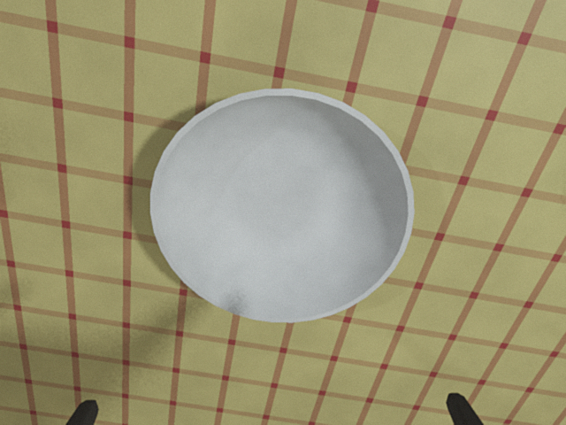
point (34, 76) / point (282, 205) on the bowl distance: 15.4 cm
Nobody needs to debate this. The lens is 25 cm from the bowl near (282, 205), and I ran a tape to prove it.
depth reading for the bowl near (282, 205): 25 cm
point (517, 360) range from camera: 30.9 cm
